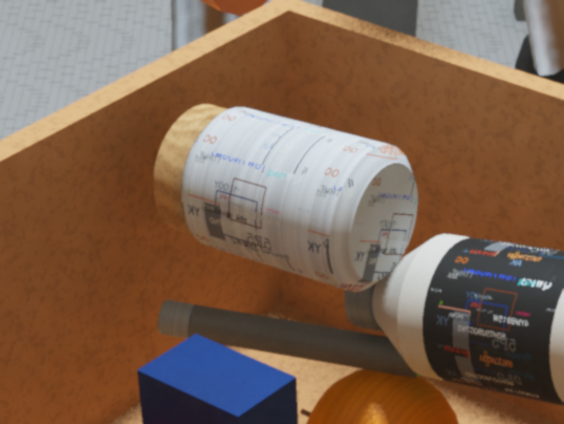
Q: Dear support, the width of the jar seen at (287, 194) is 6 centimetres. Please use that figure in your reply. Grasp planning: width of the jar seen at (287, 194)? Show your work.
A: Physical size ~ 6.0 cm (given)
No estimate is needed, so the answer is 6.0 cm.
